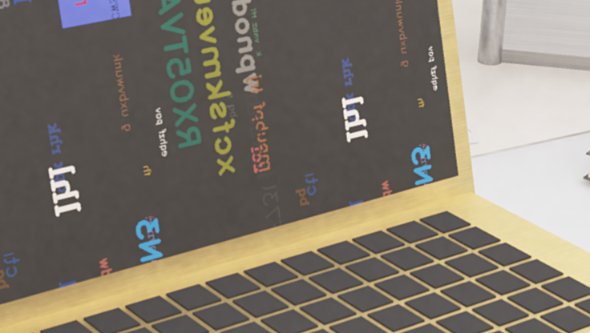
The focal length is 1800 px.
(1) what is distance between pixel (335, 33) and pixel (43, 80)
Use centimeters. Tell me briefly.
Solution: Just about 14.2 centimetres.
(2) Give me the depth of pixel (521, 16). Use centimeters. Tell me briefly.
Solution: Close to 106.9 centimetres.
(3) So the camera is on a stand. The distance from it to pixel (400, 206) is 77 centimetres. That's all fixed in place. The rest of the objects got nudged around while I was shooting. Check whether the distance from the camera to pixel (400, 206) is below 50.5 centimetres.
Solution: no
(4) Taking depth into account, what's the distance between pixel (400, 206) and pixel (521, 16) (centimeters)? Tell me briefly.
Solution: I get 29.4 centimetres.
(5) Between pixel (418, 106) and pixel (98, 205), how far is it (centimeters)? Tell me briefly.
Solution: Straight line: 16.2 centimetres.
